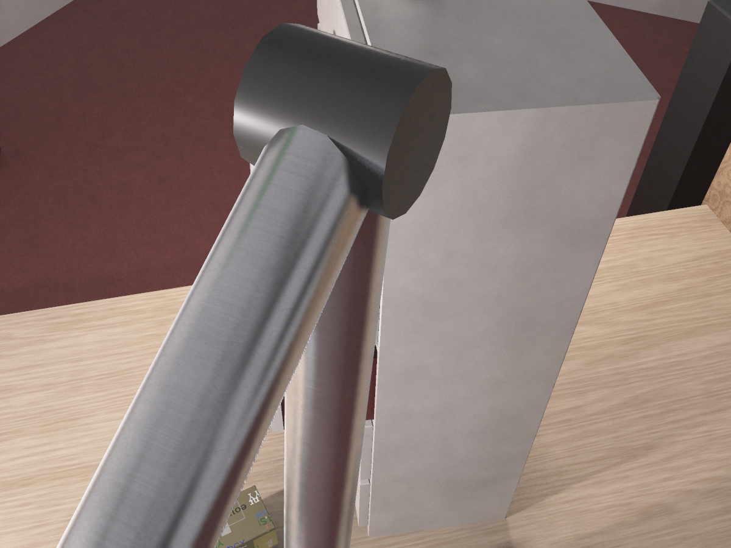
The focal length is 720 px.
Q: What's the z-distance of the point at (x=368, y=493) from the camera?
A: ~34.1 in
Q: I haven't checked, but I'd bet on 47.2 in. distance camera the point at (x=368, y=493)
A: ~34.1 in
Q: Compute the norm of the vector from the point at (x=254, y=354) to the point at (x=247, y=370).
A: ~0.3 in
